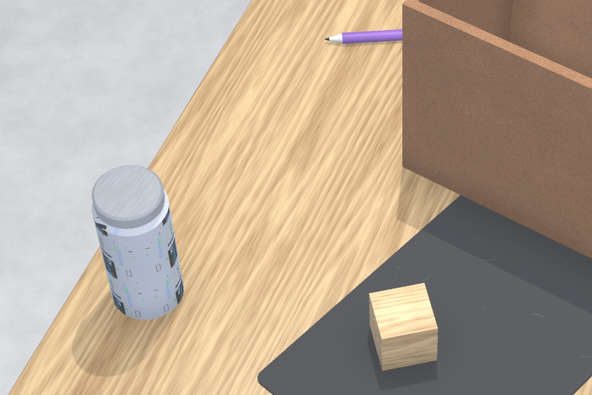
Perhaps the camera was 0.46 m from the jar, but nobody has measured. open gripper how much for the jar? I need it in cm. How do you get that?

Depth ≈ 148.5 cm
Opposite edges: (101, 249), (174, 235)
Span in the image = √((174 - 101)² + (249 - 235)²) = 74 px
Focal length ≈ 1710 px
Actual span = depth × span in the image / focal length = 148.5 × 74 / 1710 = 6.4 cm
